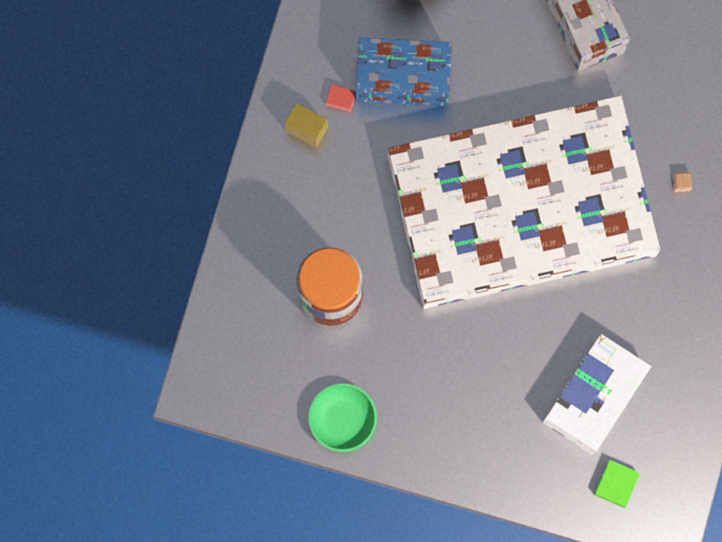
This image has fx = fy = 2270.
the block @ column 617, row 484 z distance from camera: 291 centimeters
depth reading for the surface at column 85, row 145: 366 centimeters
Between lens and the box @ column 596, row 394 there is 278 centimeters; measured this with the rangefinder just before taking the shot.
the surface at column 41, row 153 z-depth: 351 centimeters
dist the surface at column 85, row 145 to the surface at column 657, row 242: 107 centimeters
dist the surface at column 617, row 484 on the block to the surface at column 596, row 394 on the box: 11 centimeters
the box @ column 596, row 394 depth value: 278 centimeters
